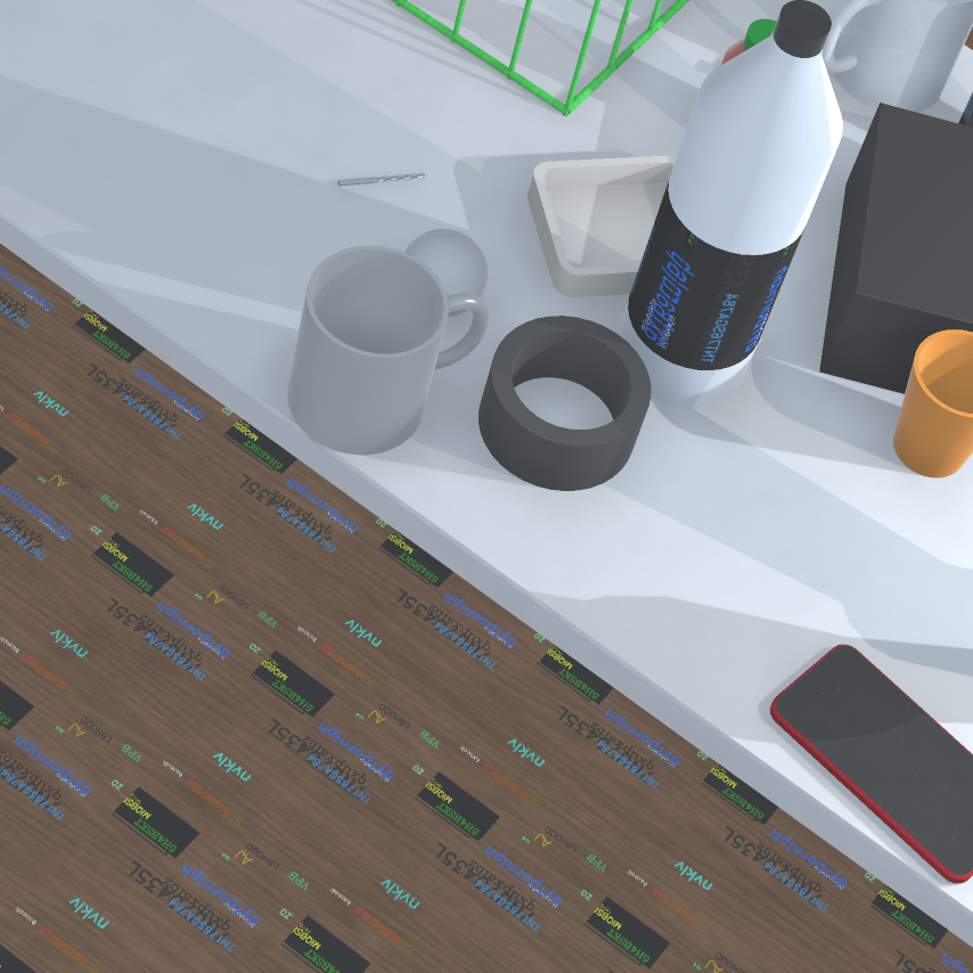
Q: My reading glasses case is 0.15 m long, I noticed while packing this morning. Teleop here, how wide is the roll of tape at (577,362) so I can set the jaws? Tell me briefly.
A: roughly 0.1 m
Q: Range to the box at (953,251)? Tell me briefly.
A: I'd say 1.81 m.
